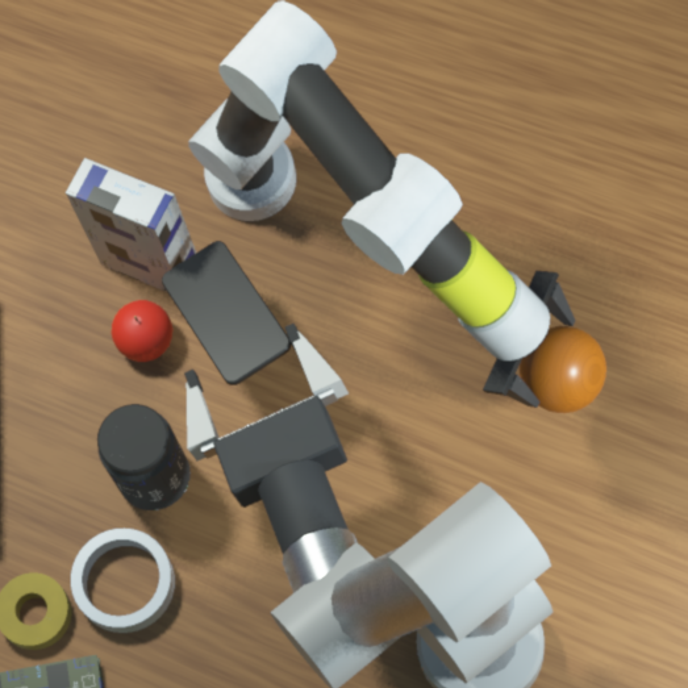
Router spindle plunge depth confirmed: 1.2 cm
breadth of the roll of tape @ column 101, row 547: 10 cm
